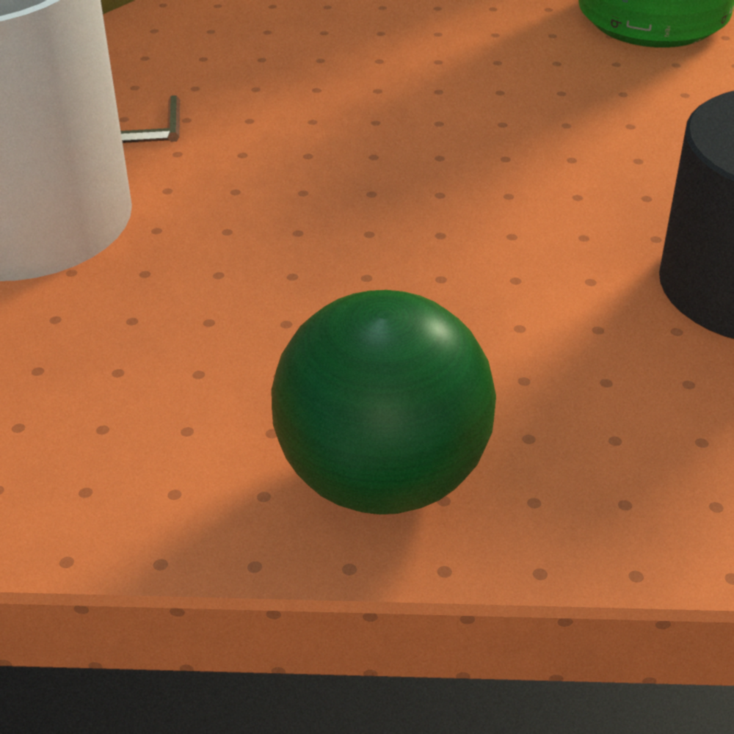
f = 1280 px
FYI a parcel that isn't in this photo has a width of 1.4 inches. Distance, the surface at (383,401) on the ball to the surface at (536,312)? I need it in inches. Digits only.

4.5

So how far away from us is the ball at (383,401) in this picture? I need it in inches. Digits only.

11.6

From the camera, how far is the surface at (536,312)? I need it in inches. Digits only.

15.5

